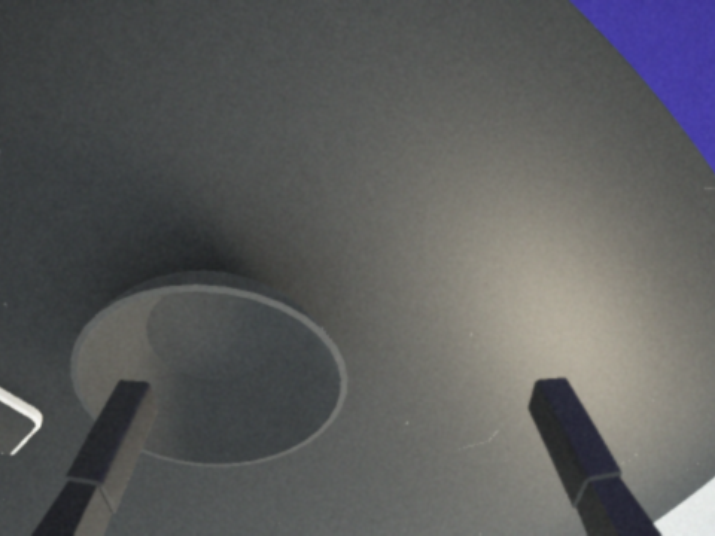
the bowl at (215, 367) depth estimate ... 238mm
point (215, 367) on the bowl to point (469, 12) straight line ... 204mm
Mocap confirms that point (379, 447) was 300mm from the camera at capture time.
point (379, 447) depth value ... 300mm
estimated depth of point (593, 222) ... 218mm
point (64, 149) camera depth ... 151mm
